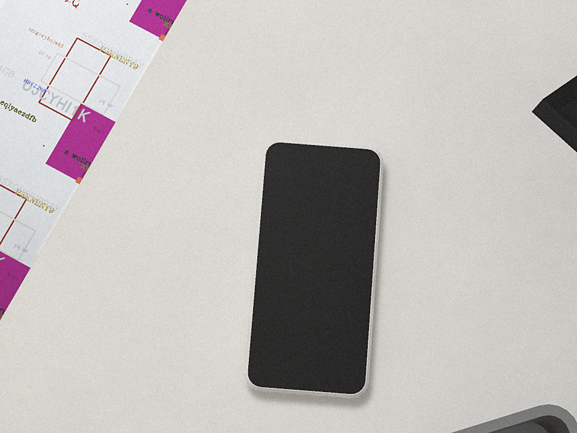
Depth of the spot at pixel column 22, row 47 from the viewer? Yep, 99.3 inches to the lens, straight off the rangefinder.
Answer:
Using the given value, 99.3 inches.
